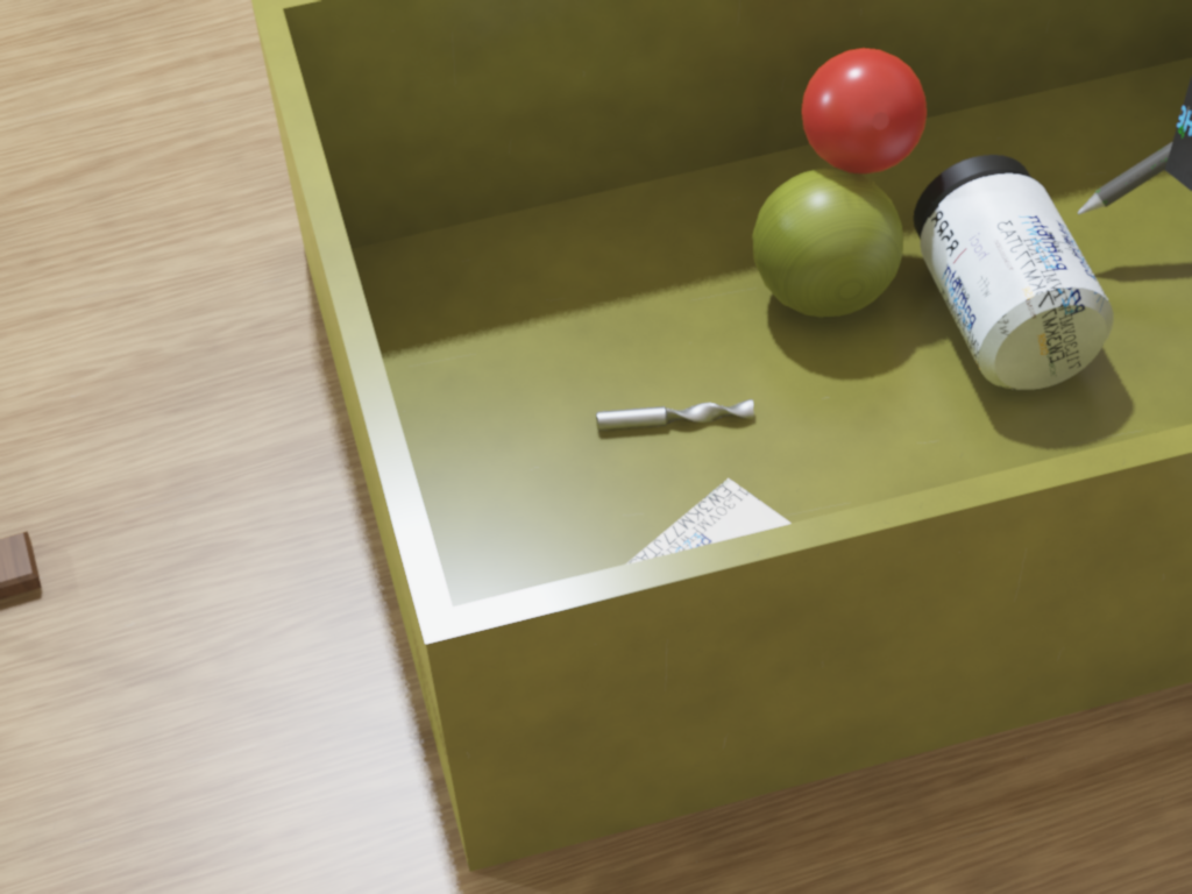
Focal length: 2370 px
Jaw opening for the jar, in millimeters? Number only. 68
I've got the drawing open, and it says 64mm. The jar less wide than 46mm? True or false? False
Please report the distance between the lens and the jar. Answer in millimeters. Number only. 1070
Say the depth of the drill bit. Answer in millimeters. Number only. 1102
